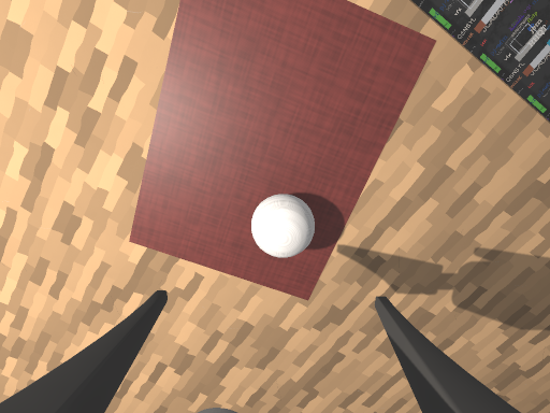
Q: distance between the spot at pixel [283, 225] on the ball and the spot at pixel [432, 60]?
~18.4 cm
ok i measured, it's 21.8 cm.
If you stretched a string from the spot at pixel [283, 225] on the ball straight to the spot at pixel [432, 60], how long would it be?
21.8 cm
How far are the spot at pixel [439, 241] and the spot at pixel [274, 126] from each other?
~24.1 cm
